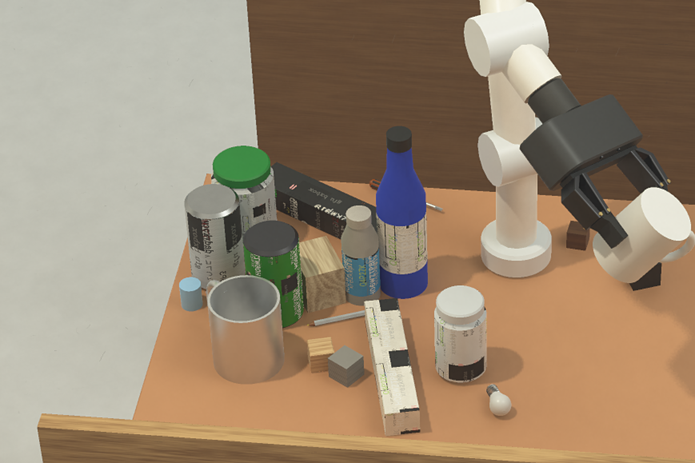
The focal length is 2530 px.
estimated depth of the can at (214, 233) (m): 3.03
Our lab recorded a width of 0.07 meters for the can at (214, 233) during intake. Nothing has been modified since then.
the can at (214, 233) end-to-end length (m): 0.13
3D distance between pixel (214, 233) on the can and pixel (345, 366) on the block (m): 0.26
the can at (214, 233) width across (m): 0.07
